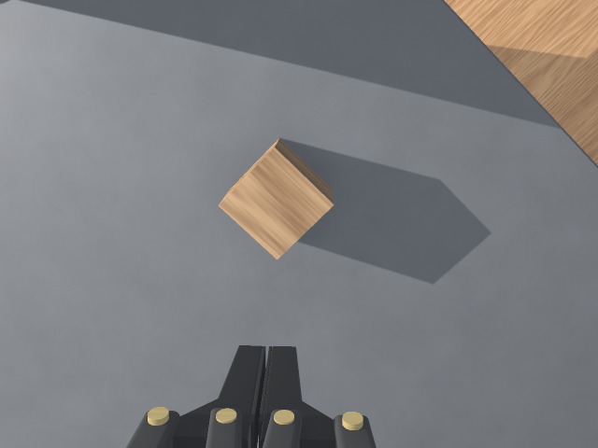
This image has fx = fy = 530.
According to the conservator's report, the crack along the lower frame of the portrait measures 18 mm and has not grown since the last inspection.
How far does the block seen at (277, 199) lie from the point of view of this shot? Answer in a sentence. The depth is 367 mm.
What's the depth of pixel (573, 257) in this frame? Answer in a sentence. I'd say 434 mm.
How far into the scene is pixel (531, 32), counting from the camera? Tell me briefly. Around 1115 mm.
